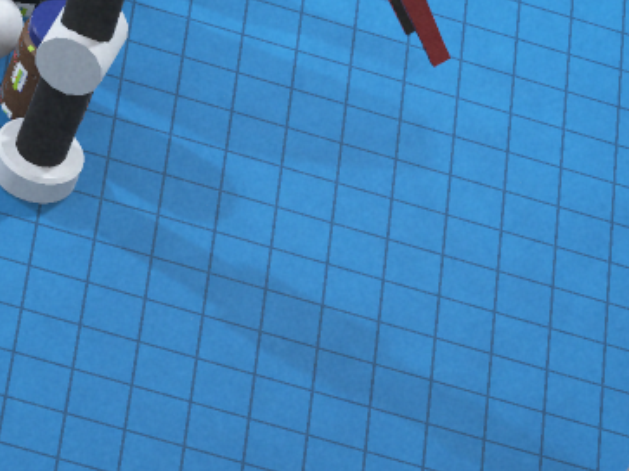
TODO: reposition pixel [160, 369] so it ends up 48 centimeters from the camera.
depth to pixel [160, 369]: 461 centimeters
